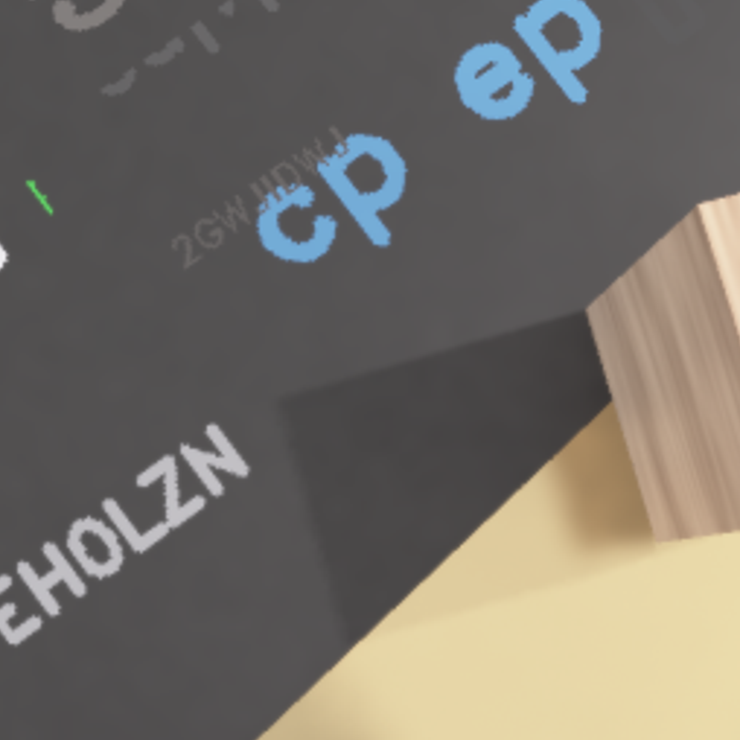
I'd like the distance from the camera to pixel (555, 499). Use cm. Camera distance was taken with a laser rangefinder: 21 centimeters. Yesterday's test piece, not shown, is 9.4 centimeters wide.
21
